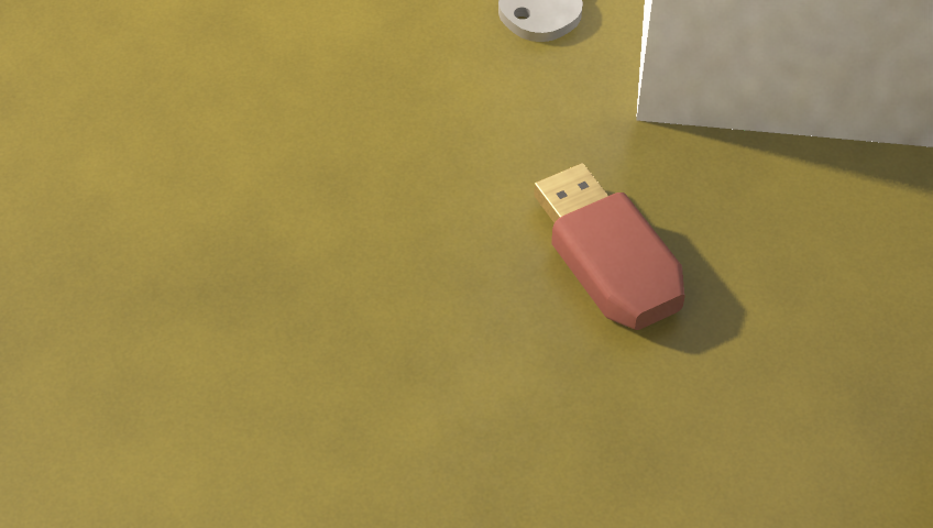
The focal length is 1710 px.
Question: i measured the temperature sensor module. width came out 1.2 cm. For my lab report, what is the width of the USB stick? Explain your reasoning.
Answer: Depth ≈ 34.9 cm
Endpoints: (573, 272), (643, 219)
Span in the image = √((643 - 573)² + (272 - 219)²) = 88 px
True span = depth × span in the image / focal length = 34.9 × 88 / 1710 = 1.8 cm
